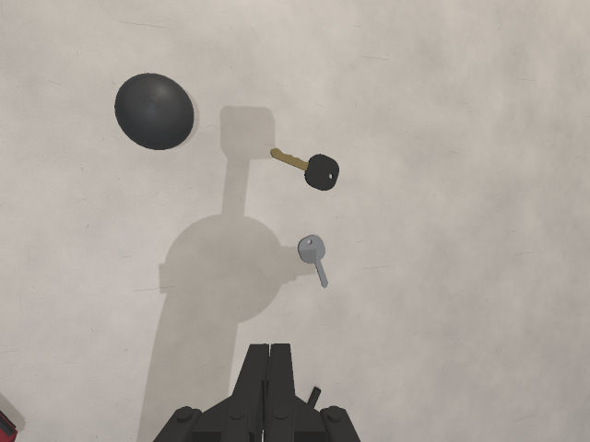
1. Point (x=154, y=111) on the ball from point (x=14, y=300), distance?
15 centimetres
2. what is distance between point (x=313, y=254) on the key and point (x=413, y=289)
11 centimetres
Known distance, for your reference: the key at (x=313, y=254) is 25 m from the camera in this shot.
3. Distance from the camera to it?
It looks closer to 25 centimetres, so I'd double-check that 25 m.
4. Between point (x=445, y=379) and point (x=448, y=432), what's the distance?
5 centimetres
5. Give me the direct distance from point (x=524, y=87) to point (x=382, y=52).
17 centimetres
